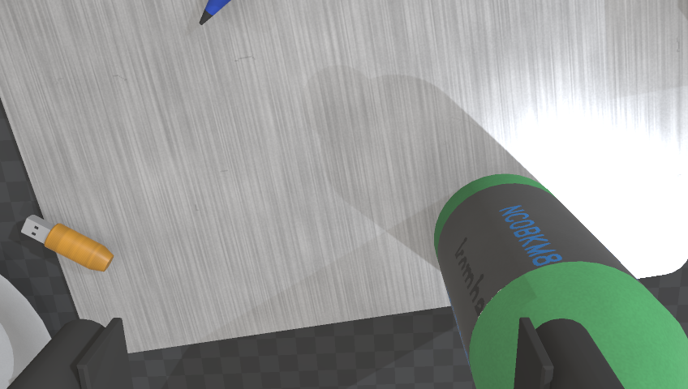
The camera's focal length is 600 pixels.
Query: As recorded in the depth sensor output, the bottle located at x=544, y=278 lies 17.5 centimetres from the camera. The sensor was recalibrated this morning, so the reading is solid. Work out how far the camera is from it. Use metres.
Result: 0.175 m
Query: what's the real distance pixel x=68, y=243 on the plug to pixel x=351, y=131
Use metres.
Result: About 0.14 m
